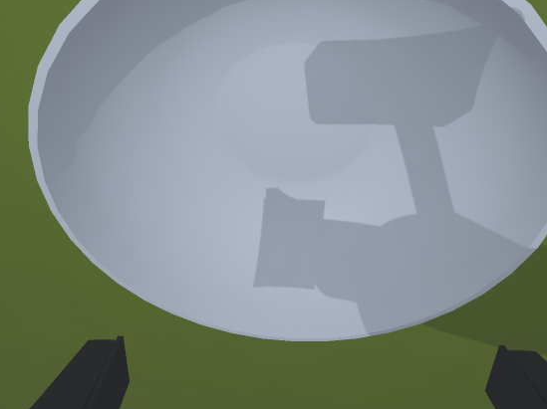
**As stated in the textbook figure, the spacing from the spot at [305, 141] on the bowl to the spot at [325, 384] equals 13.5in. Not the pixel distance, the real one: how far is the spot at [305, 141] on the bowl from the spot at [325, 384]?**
13.5in

